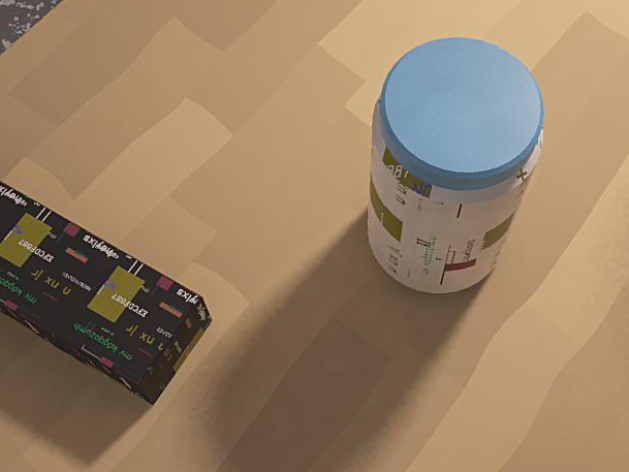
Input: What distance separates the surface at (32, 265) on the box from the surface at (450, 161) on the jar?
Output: About 221 mm.
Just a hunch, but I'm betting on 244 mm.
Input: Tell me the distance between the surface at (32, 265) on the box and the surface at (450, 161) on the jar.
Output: About 221 mm.
